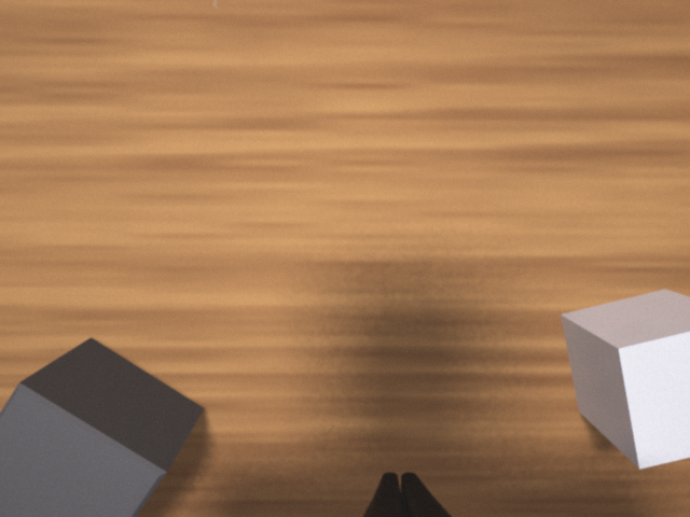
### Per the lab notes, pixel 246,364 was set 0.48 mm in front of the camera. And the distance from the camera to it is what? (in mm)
It looks closer to 135 mm, so I'd double-check that 0.48 mm.

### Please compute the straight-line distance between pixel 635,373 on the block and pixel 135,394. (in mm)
They're about 113 mm apart.

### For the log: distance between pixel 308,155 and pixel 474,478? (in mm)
Estimated: 99 mm.

